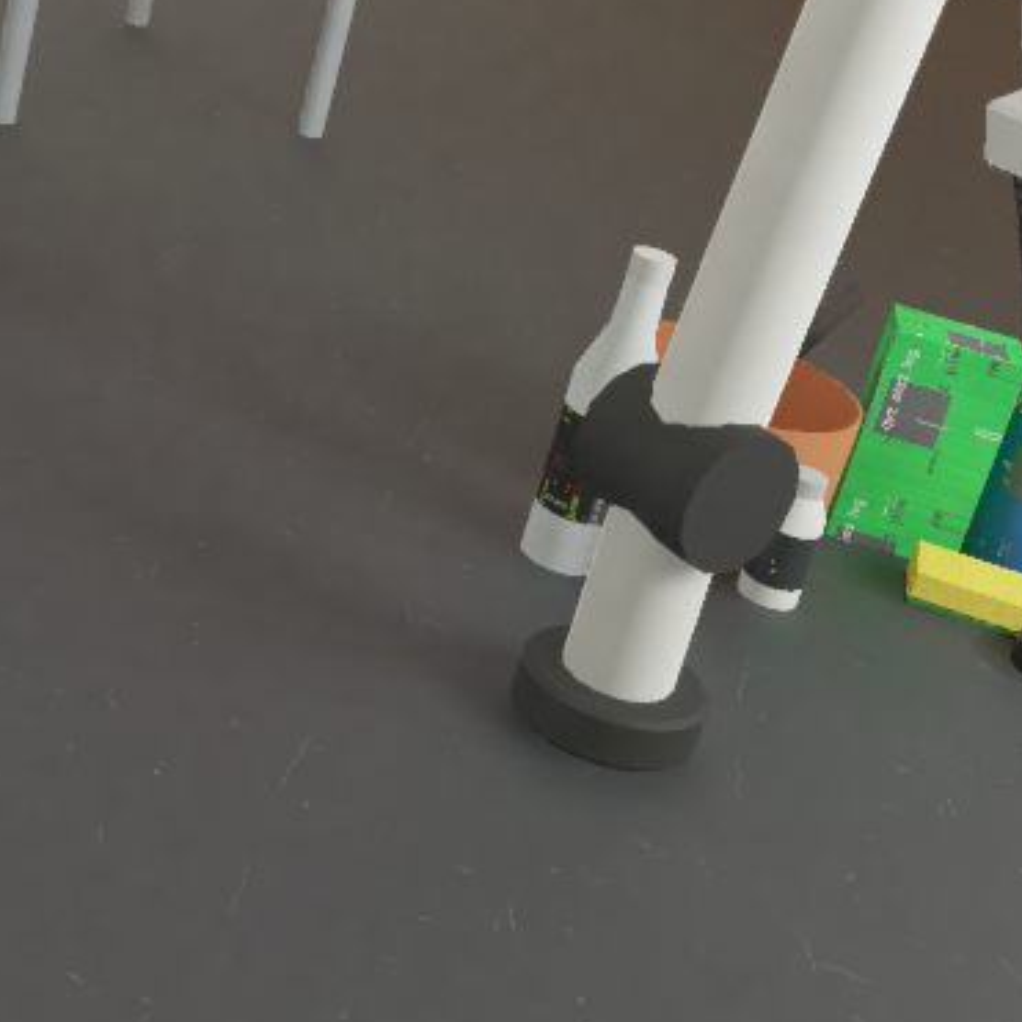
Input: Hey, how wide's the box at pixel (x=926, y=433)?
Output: roughly 0.1 metres
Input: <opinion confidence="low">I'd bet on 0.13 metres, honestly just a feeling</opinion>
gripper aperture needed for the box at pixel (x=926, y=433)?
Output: roughly 0.1 metres
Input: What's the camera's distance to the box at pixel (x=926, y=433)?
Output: roughly 1.7 metres
